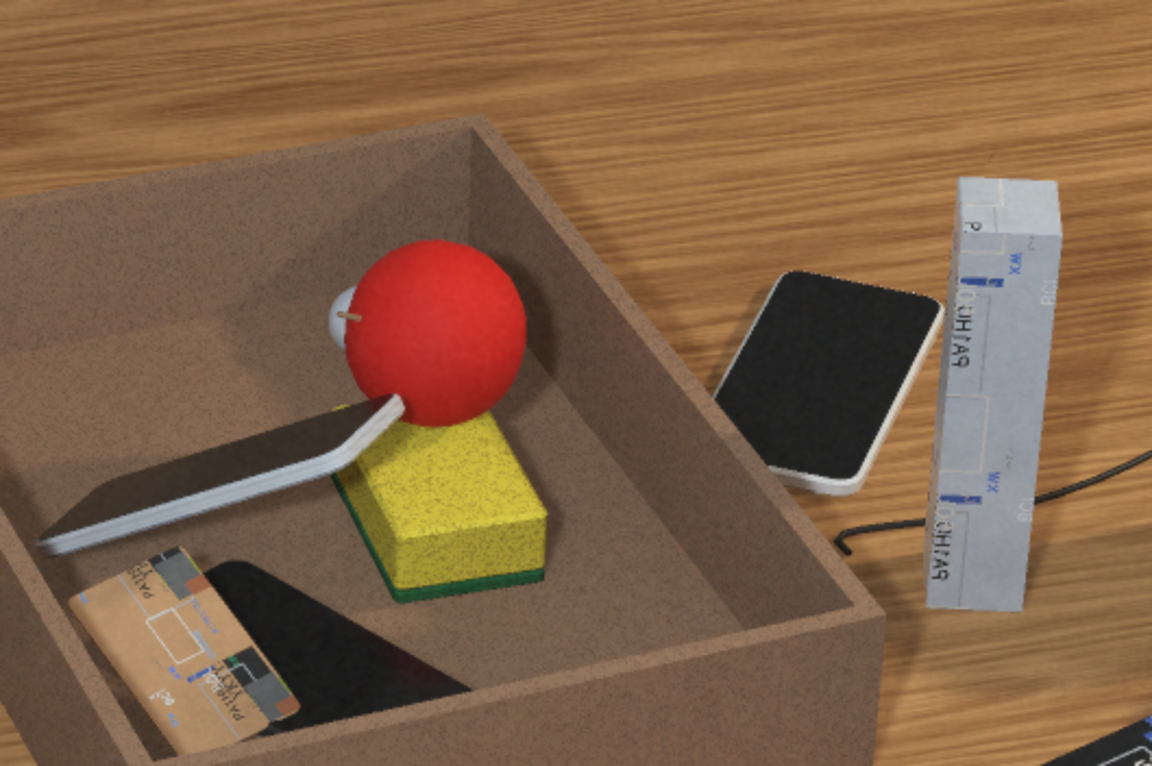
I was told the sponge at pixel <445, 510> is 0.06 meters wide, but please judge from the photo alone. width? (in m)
0.07 meters
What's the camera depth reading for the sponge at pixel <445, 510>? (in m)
2.15 meters
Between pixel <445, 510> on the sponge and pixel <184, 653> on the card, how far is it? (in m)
0.13 meters
